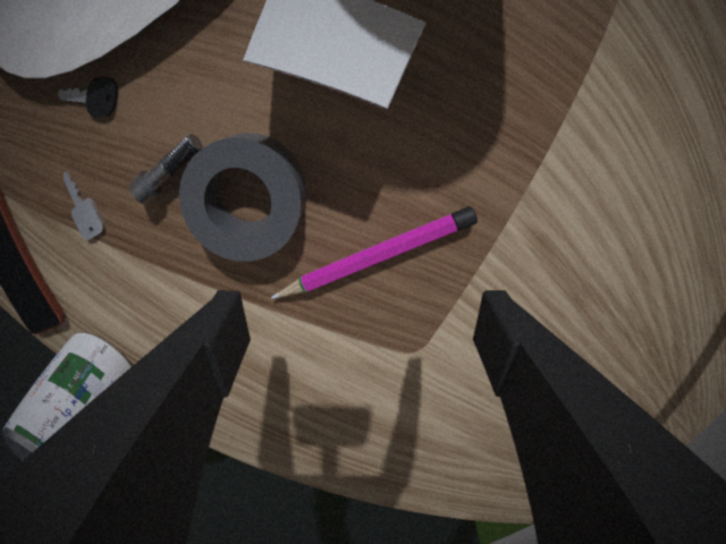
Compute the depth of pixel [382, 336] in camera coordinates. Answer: ~20 cm
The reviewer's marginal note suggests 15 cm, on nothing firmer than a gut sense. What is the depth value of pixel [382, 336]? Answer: ~20 cm
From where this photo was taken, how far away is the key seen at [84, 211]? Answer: ~15 cm
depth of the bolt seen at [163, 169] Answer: ~13.4 cm
